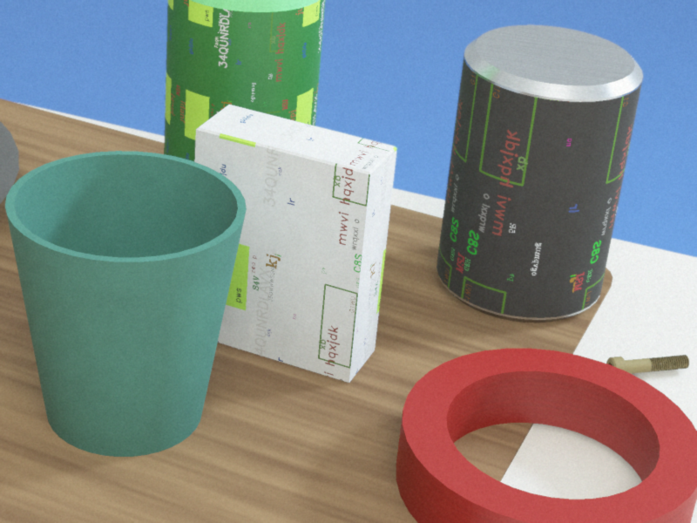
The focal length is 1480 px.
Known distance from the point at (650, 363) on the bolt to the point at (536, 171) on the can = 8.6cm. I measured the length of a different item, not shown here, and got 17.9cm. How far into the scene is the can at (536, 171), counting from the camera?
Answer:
55.5cm
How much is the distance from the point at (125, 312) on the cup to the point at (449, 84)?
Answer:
186.5cm
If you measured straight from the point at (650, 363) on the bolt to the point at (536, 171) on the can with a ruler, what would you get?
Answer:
8.6cm
